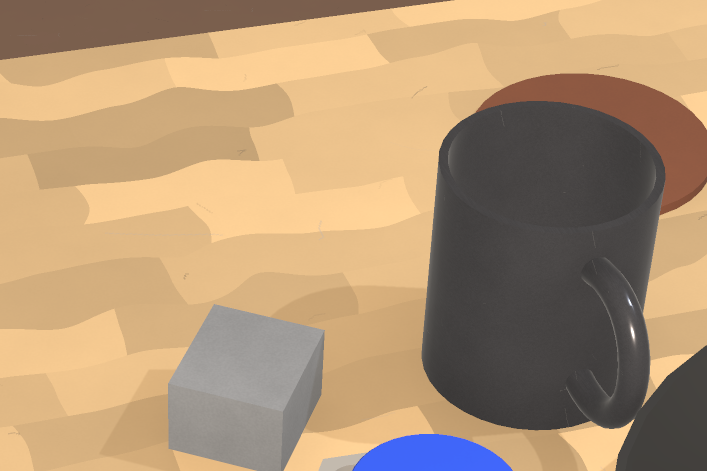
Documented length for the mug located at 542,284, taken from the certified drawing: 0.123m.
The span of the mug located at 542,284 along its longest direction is 0.123m.
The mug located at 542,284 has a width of 0.08m.
